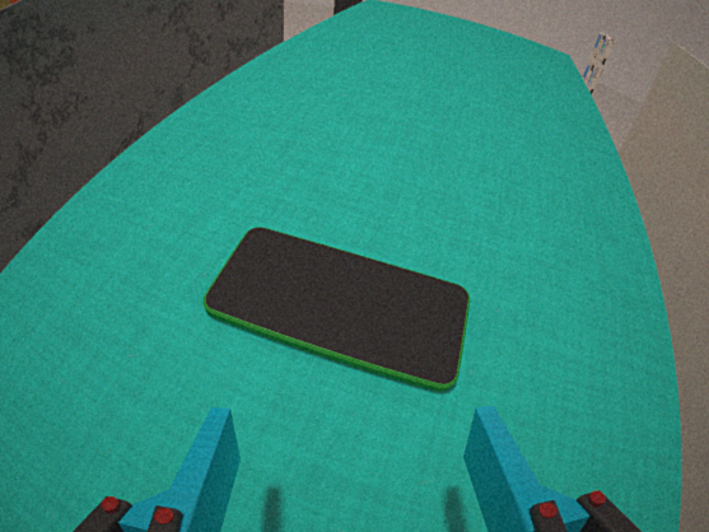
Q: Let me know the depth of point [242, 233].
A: approximately 10.4 in
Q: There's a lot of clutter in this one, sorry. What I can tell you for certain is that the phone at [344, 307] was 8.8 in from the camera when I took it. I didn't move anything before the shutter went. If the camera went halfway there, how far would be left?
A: 4.4 in
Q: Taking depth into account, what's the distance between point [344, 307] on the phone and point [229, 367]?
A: approximately 2.9 in
